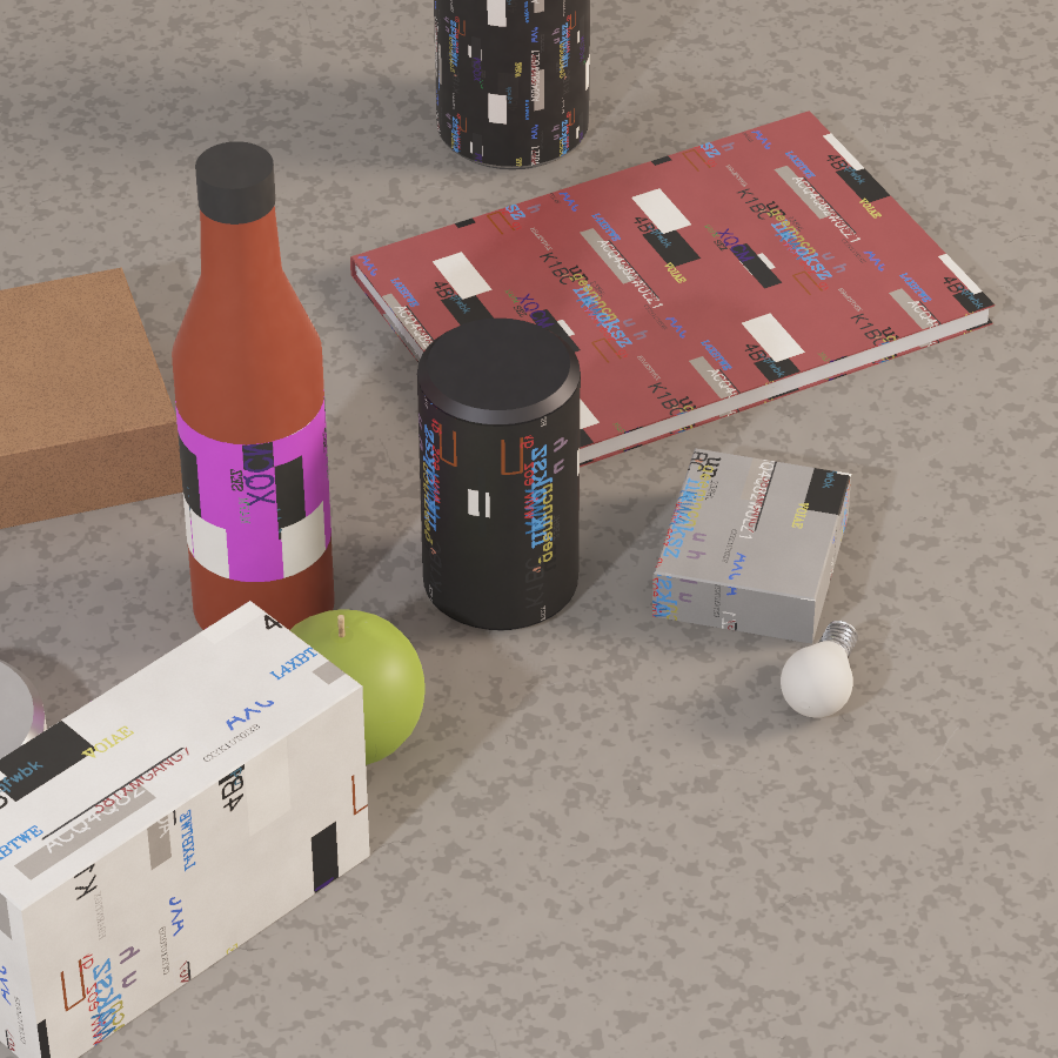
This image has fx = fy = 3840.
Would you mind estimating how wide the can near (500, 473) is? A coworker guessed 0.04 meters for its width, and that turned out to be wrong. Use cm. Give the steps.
Depth ~ 157.1 cm
Endpoints: (420, 473), (578, 473)
Span in the image = 578 - 420 = 158 px
Real span = depth * span in the image / focal length = 157.1 * 158 / 3840 = 6.5 cm
